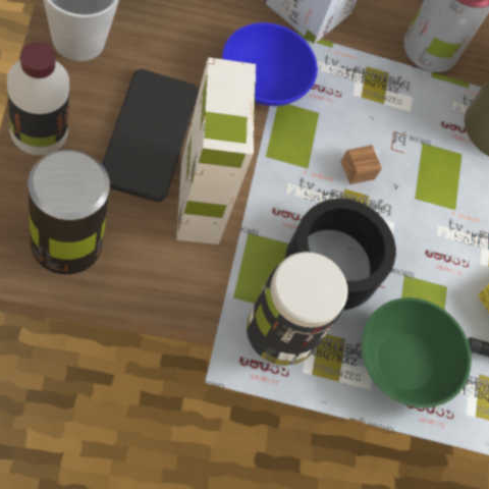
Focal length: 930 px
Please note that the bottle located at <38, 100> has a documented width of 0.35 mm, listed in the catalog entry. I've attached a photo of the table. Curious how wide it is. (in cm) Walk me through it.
0.35 mm can't be right, so I'll go by the picture.
Distance from the camera: about 84.4 cm
Opposite edges: (8, 98), (68, 98)
Apparent size = 68 - 8 = 60 px
True size = distance from the camera * apparent size / focal length = 84.4 * 60 / 930 = 5.4 cm
